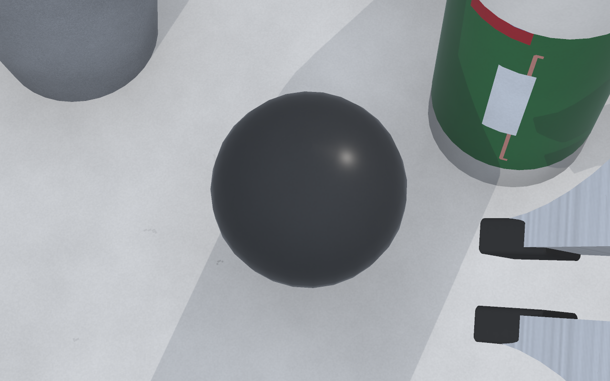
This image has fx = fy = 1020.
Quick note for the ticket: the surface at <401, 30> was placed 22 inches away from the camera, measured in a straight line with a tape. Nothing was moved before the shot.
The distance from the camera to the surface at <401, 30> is 22 inches.
